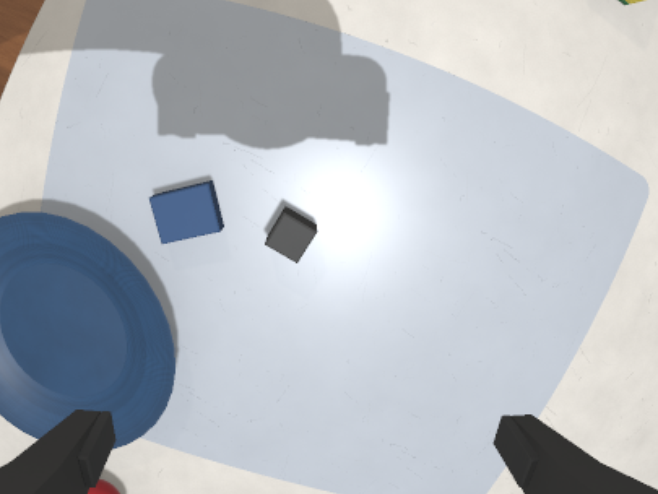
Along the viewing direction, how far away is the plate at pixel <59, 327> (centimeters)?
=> 33.5
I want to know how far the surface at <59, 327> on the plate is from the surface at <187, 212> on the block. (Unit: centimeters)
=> 15.3
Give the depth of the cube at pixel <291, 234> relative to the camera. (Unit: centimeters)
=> 30.2
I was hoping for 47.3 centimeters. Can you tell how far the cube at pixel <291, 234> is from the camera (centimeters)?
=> 30.2
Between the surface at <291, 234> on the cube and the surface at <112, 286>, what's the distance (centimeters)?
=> 14
